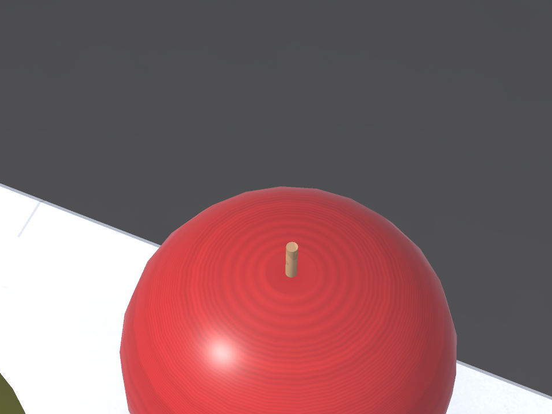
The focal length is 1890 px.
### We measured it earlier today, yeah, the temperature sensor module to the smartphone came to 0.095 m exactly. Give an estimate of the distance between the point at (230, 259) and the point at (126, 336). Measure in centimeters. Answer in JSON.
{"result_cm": 3.2}

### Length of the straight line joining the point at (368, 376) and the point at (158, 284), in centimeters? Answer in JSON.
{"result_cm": 5.2}

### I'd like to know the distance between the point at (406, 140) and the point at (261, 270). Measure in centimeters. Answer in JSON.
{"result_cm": 97.4}

